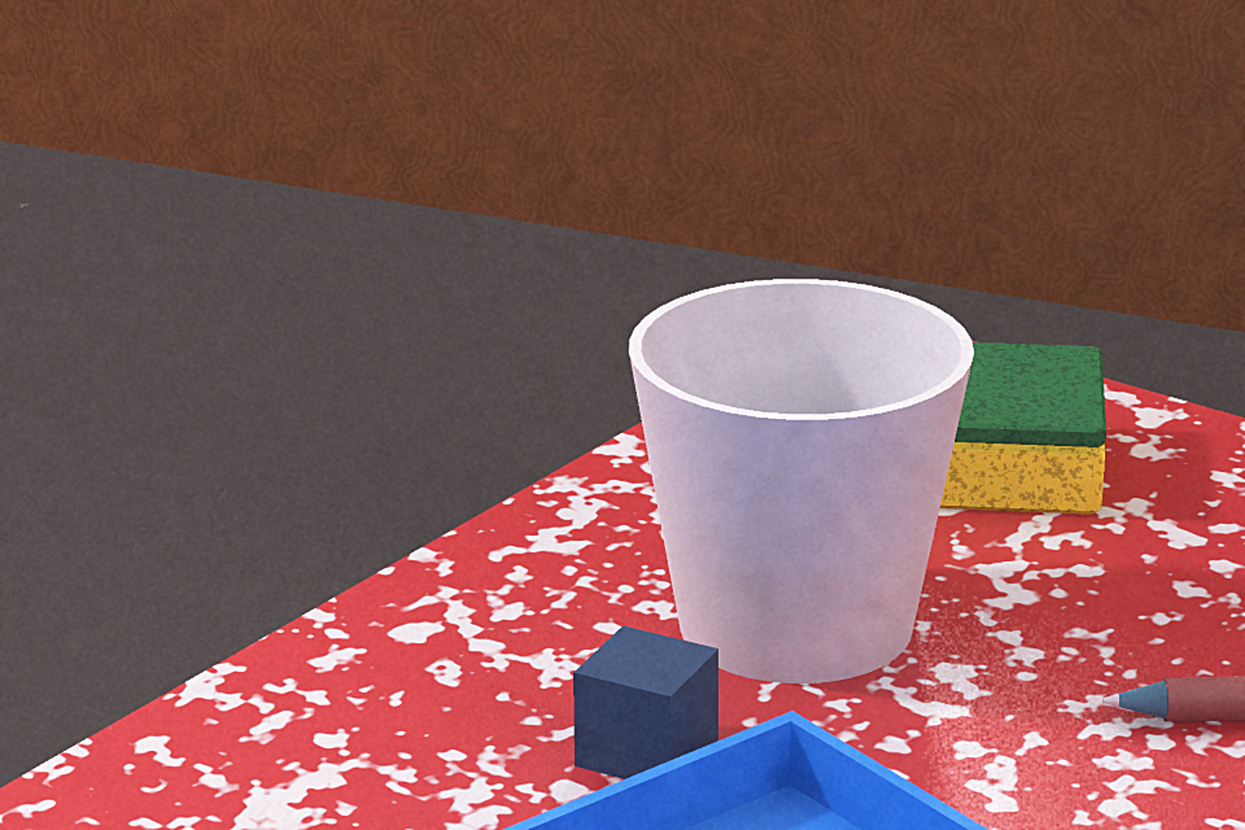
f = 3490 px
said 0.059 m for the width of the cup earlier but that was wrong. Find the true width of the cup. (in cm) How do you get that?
Distance from the camera: about 88.5 cm
Edges: (646, 445), (938, 510)
Apparent size = sqrt((938 - 646)^2 + (510 - 445)^2) = 299 px
True size = distance from the camera * apparent size / focal length = 88.5 * 299 / 3490 = 7.6 cm
